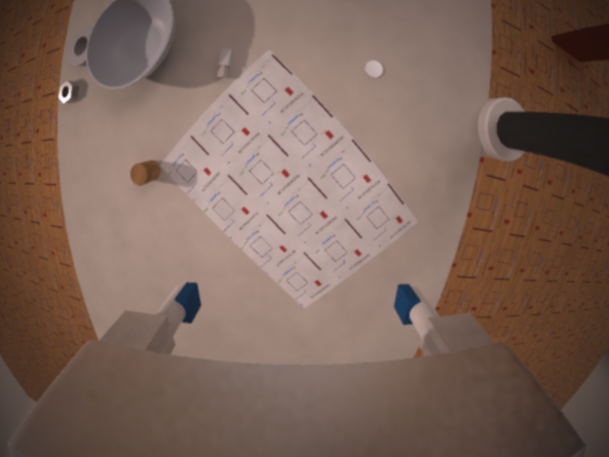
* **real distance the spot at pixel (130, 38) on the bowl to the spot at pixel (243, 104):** 21 cm
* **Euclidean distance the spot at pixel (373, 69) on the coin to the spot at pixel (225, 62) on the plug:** 18 cm
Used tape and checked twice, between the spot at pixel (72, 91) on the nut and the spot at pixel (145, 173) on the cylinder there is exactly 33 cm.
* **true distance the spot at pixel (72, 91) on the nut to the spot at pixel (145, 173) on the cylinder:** 33 cm
